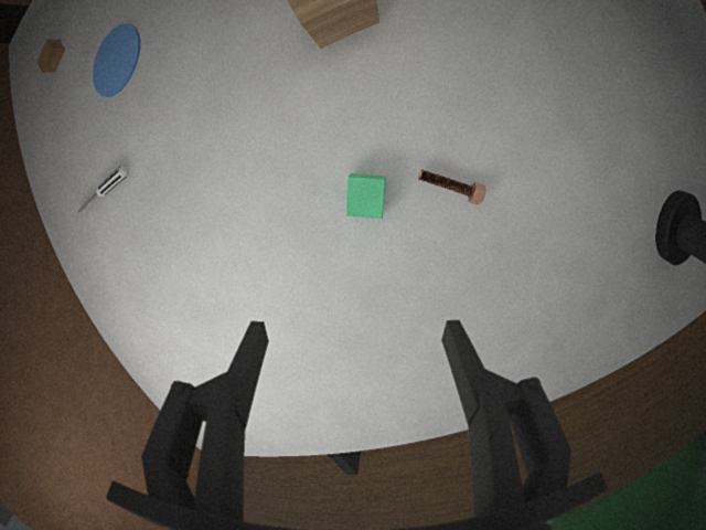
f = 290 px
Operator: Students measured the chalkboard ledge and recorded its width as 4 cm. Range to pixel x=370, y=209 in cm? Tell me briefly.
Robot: 23 cm.
